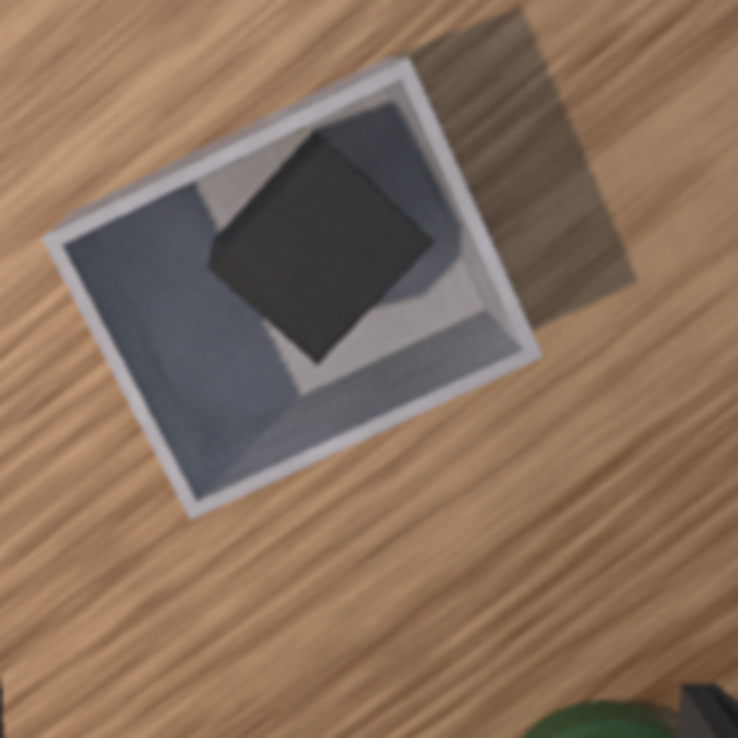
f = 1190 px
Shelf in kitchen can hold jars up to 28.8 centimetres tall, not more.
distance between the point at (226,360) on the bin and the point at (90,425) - 6.7 centimetres.
